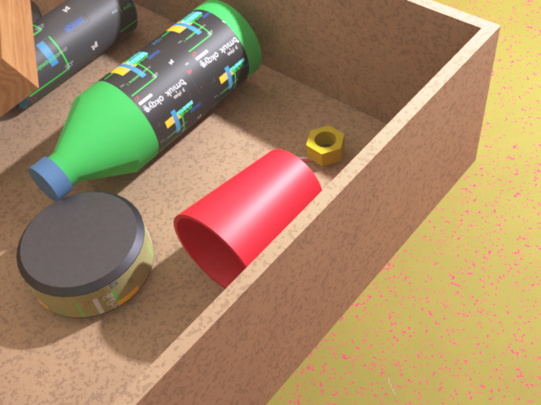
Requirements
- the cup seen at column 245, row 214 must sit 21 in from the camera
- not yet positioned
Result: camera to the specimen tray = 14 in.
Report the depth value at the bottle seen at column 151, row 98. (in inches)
The bottle seen at column 151, row 98 is at a depth of 19.4 in.

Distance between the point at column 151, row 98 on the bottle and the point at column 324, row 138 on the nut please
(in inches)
From the point at column 151, row 98 on the bottle to the point at column 324, row 138 on the nut it is 5.2 in.

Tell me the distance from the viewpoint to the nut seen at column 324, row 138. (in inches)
The camera is separated from the nut seen at column 324, row 138 by 20.7 in.

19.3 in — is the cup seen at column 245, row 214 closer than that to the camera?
Yes.

